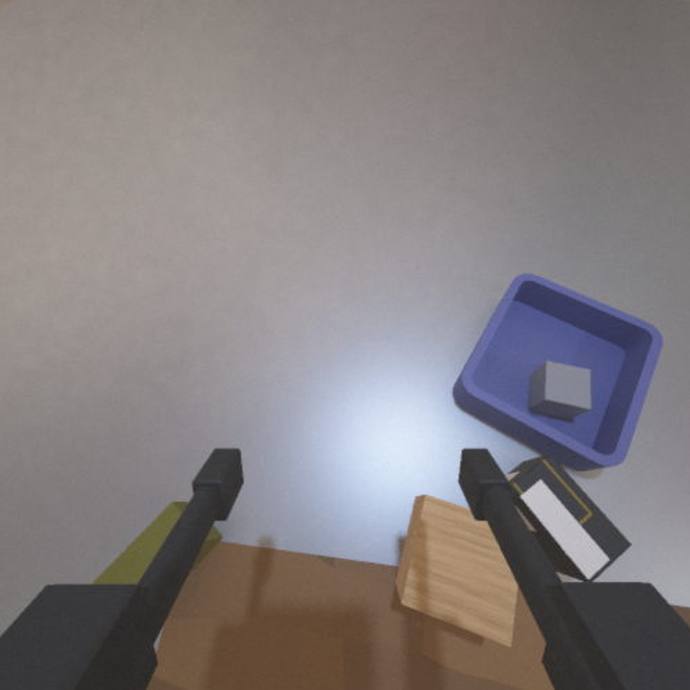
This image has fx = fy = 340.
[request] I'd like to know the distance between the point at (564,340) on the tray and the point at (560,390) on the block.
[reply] roughly 70 millimetres
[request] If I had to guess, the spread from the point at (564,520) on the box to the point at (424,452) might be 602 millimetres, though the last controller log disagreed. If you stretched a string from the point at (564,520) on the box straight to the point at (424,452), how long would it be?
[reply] roughly 97 millimetres
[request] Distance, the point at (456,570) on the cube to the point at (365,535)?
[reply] roughly 77 millimetres
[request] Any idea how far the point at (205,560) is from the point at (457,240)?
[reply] roughly 352 millimetres
